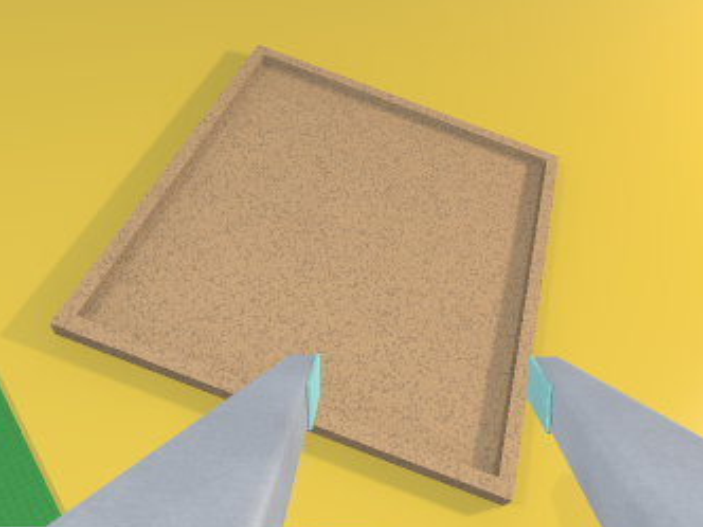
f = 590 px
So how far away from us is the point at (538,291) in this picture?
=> 32.5cm.
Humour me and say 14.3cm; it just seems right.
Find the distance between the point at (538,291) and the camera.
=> 32.5cm.
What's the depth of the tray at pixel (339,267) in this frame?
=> 31.8cm.
